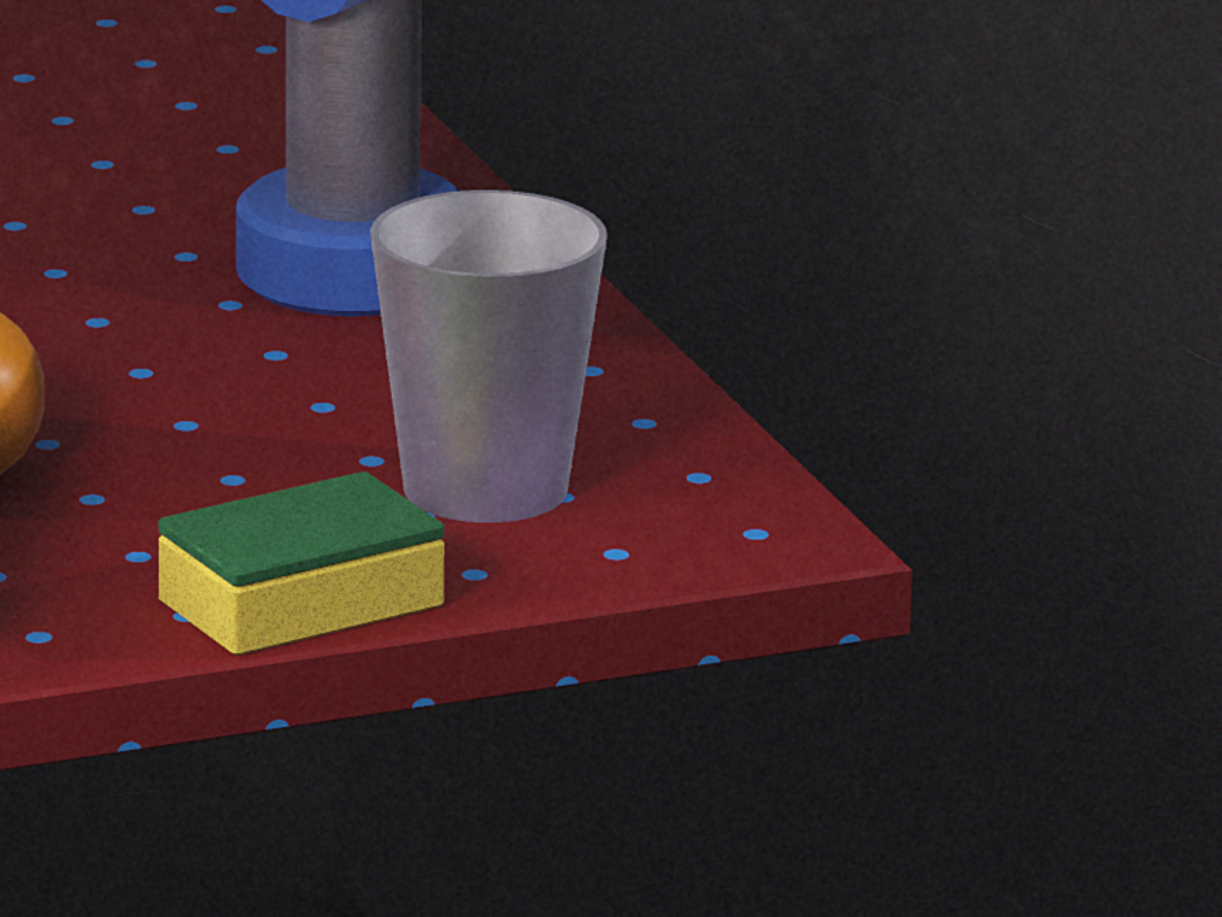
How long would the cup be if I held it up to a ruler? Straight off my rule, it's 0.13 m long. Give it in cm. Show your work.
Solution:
True size = 13.0 cm (as stated)
So the length is 13.0 cm.
